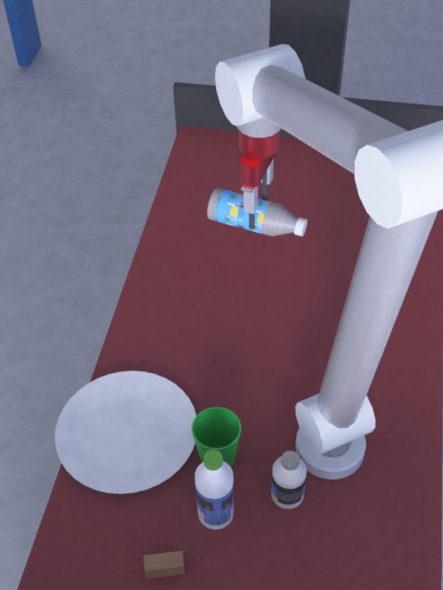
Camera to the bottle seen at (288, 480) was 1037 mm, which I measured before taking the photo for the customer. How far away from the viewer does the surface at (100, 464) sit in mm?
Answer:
1133 mm
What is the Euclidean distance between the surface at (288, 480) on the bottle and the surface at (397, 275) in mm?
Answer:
377 mm
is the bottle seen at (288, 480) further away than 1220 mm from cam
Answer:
no
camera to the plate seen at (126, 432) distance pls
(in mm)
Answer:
1167 mm
